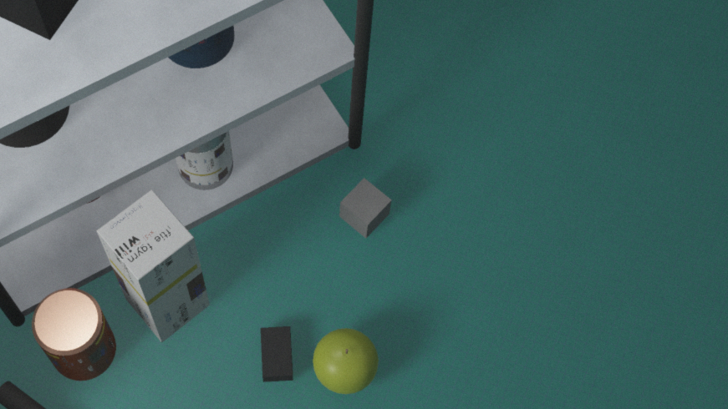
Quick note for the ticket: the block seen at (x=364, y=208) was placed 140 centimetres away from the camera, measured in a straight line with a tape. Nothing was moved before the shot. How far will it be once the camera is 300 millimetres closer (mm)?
1100
